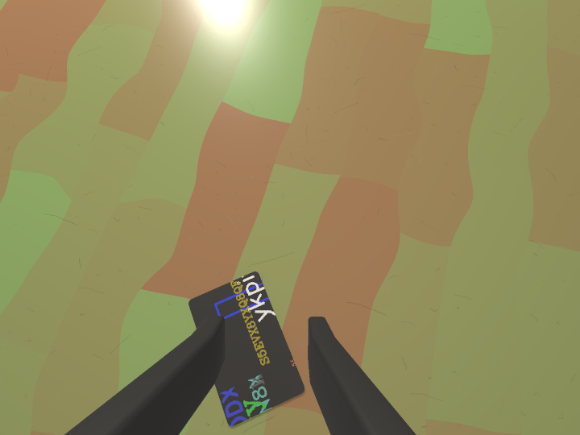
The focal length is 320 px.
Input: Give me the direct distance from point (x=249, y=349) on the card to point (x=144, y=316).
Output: 7.8 cm
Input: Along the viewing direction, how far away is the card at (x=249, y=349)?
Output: 21.6 cm
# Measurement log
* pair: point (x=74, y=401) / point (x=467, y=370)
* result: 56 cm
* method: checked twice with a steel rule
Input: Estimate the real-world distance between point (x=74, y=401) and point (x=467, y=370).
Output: 56 cm
